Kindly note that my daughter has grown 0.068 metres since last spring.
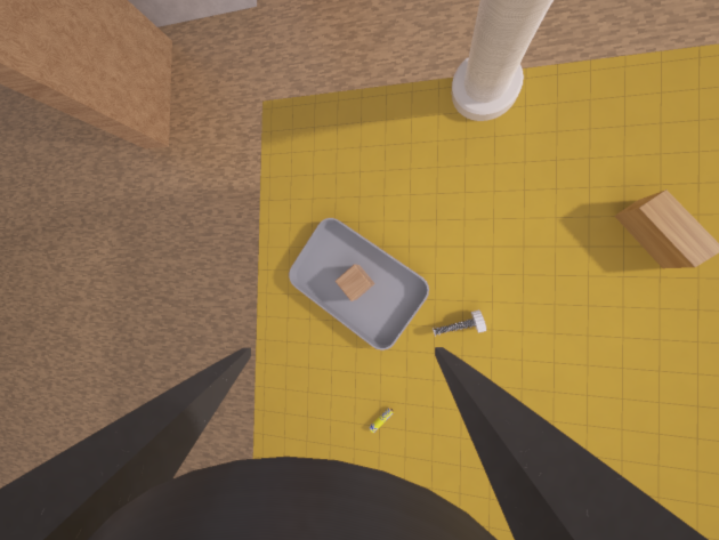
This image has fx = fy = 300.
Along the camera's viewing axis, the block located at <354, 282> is 0.424 metres out.
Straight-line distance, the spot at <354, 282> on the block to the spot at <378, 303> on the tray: 0.056 metres.
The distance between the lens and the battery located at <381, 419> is 0.441 metres.
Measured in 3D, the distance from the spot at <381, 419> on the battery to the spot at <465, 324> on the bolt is 0.185 metres.
